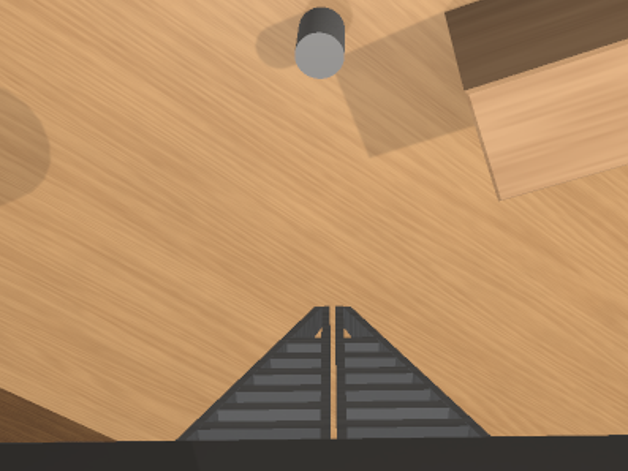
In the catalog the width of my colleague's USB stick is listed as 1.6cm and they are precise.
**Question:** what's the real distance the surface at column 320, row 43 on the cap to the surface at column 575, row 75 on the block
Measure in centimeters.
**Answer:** Around 10.9cm, point to point.

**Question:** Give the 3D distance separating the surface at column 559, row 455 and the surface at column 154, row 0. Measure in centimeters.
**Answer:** 31.5cm

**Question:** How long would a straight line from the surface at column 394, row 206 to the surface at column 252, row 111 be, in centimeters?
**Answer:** About 9.3cm.

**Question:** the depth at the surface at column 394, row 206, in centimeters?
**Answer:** It's about 42.2cm away.

